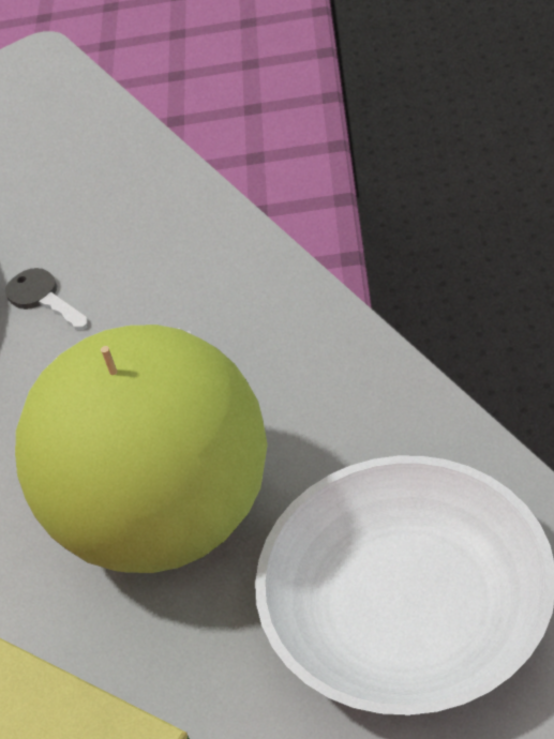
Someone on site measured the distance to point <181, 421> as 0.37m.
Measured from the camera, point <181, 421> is 0.37m away.
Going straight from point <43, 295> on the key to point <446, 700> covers 0.26m.
